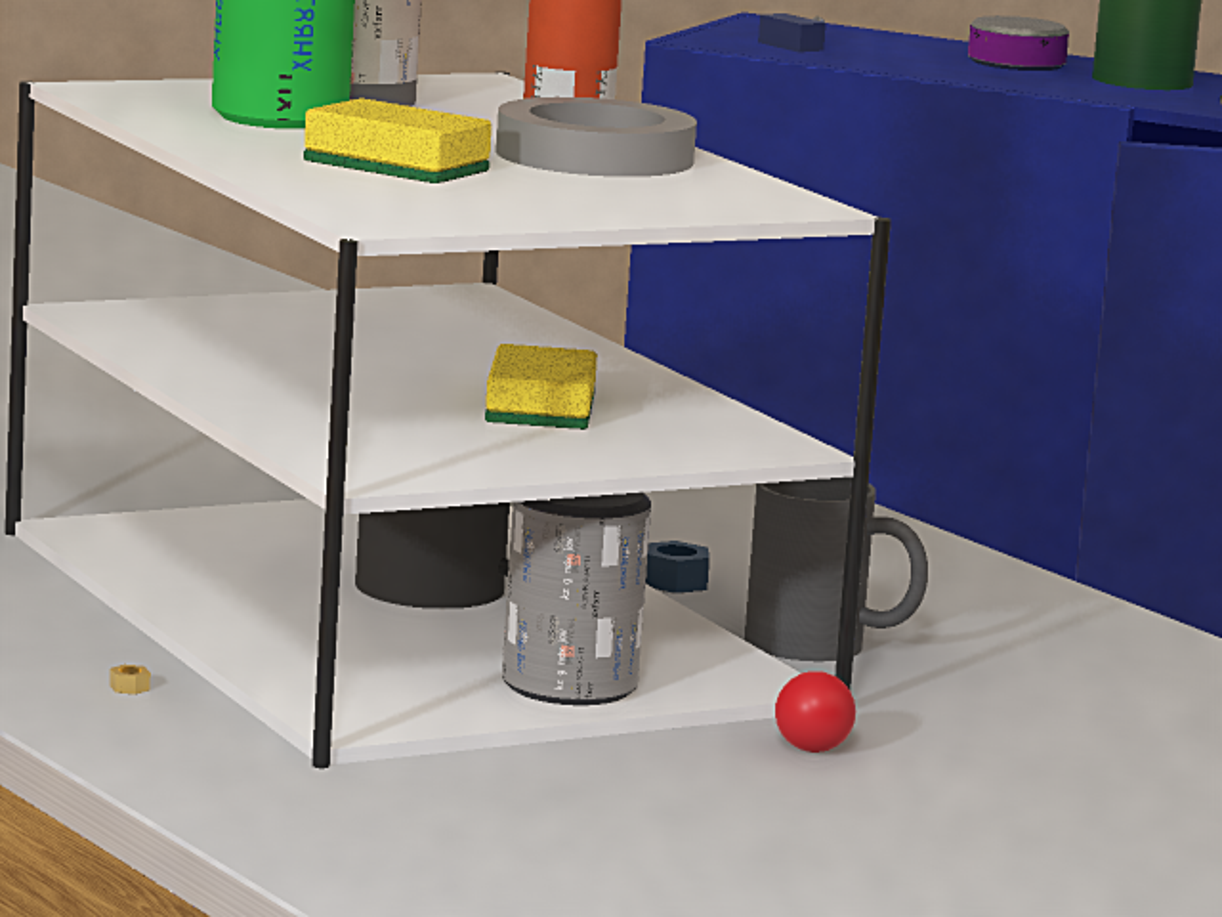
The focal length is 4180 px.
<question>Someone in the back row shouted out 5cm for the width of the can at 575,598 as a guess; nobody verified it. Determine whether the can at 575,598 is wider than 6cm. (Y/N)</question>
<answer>Y</answer>
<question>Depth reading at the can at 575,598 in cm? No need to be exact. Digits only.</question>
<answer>222</answer>
